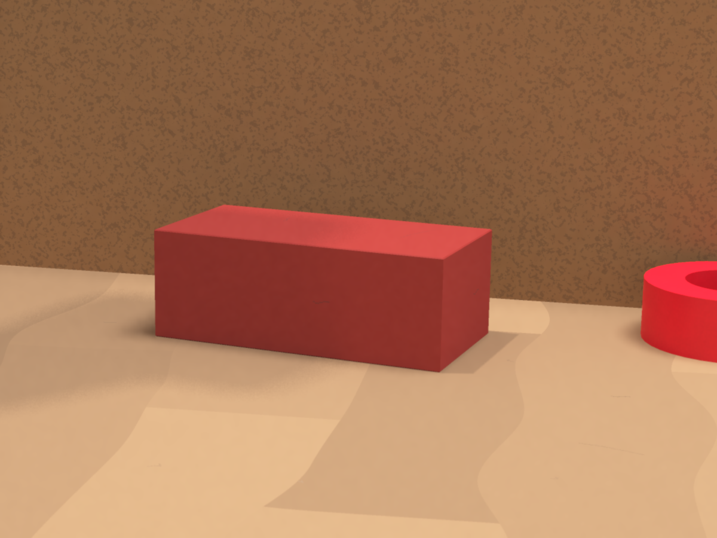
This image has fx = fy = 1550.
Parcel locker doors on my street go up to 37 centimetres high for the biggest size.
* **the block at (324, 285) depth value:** 46 centimetres
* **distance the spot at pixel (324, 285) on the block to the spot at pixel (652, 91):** 14 centimetres
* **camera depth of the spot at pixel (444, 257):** 44 centimetres
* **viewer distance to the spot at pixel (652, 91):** 51 centimetres
